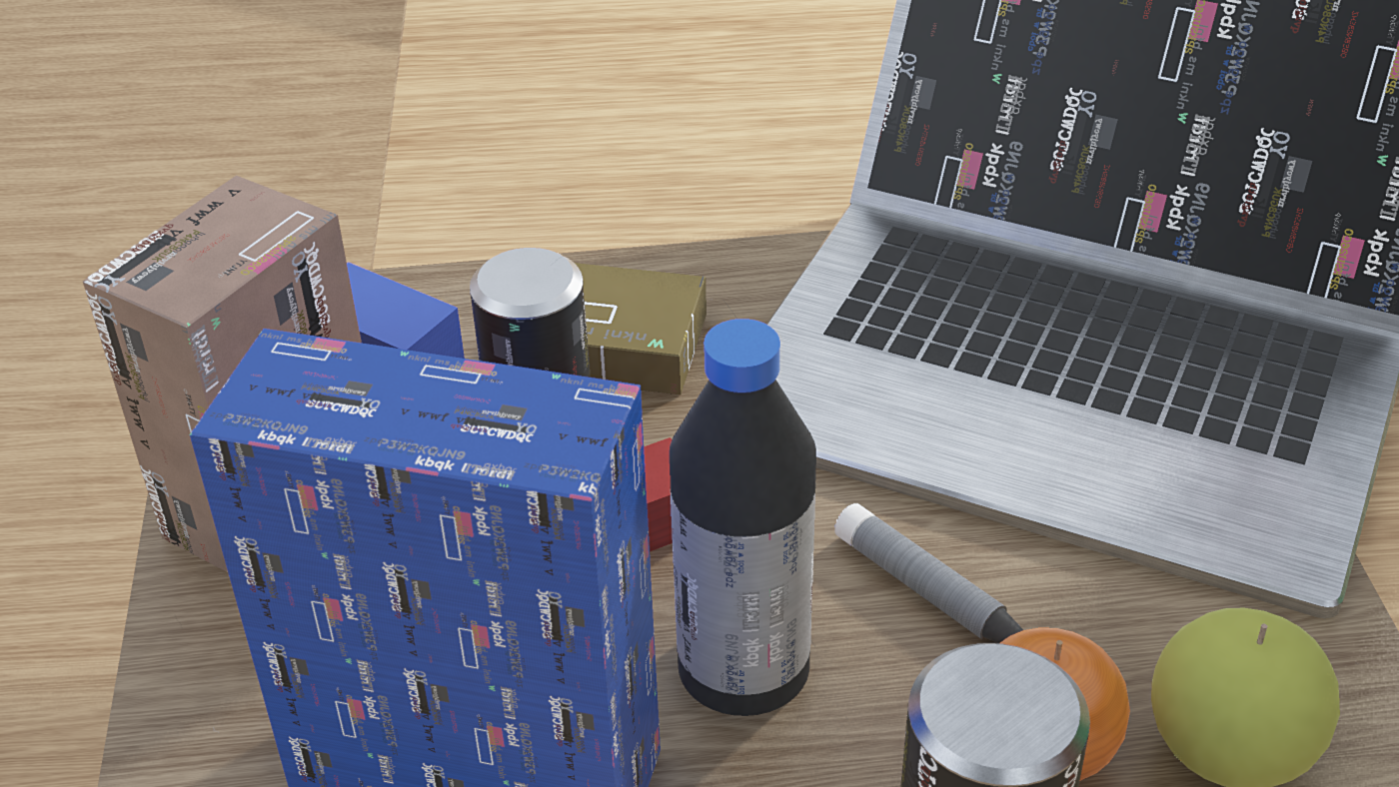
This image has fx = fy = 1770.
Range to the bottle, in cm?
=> 72.3 cm.
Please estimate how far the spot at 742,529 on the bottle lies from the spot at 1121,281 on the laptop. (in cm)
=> 39.1 cm.
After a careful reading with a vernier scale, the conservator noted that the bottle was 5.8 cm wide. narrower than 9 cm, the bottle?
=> Yes.
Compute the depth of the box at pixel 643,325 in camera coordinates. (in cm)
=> 95.3 cm.
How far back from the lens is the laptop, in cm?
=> 100.1 cm.
